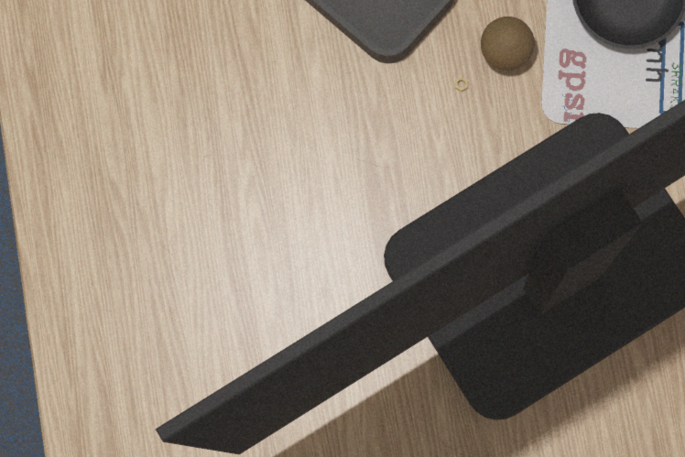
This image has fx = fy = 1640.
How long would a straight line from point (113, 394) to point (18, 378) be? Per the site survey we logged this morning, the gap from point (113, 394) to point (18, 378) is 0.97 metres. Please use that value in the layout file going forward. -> 0.97 metres
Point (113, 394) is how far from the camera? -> 1.59 metres
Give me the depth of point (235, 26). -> 1.64 metres
